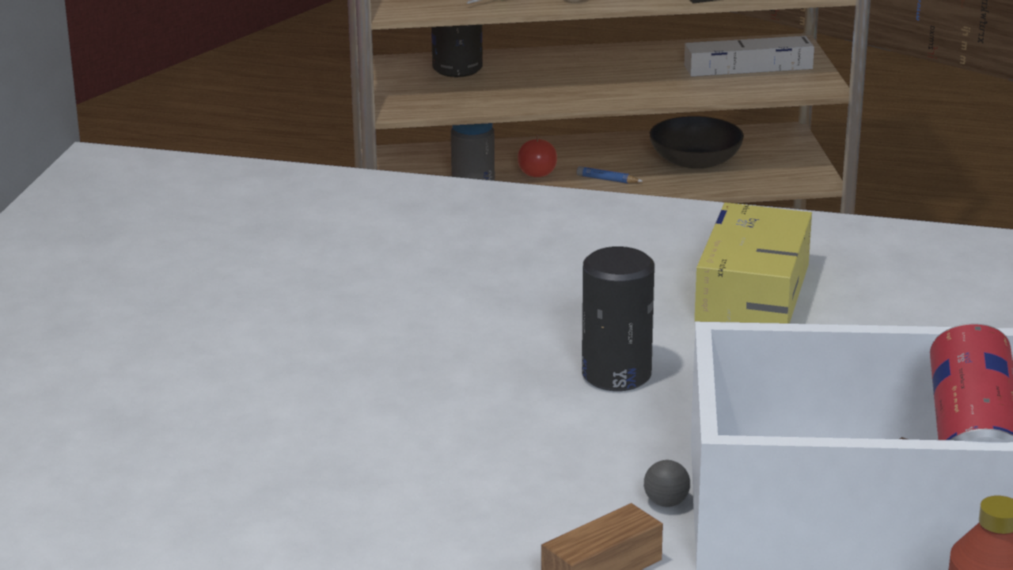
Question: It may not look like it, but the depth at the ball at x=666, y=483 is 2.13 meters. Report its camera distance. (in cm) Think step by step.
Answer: Distance = 213.0 cm (your figure)
There's nothing to calculate: the depth is 213.0 cm.
